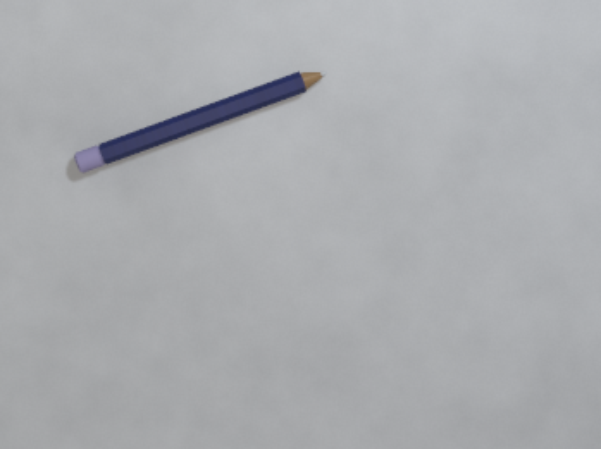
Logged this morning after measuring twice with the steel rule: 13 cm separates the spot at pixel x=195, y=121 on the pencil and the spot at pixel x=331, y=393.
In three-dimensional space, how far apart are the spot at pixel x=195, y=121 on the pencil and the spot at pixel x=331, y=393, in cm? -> The stated value is 13 centimeters.
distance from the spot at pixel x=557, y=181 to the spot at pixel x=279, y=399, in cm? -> 14.9 centimeters
